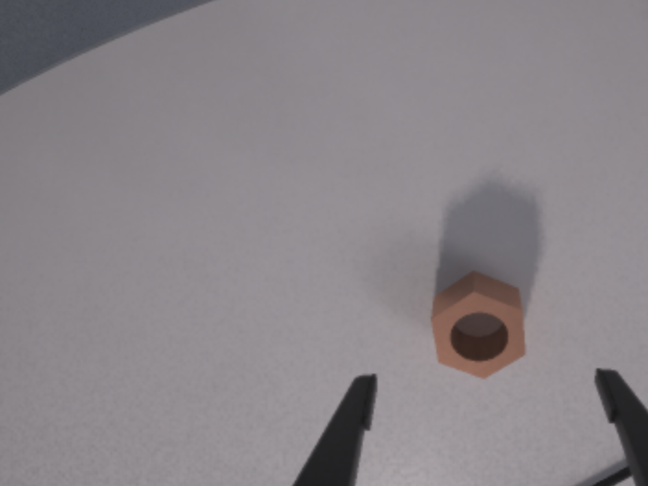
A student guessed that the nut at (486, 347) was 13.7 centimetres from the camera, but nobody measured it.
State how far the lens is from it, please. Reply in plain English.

Along the camera's viewing axis, the nut at (486, 347) is 19.9 centimetres out.

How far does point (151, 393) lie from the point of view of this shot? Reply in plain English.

Point (151, 393) is at a depth of 26.1 centimetres.

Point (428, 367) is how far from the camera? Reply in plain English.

The distance between the lens and point (428, 367) is 21.8 centimetres.

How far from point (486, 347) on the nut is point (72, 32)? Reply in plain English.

The vector from point (486, 347) on the nut to point (72, 32) has a length of 95.1 centimetres.

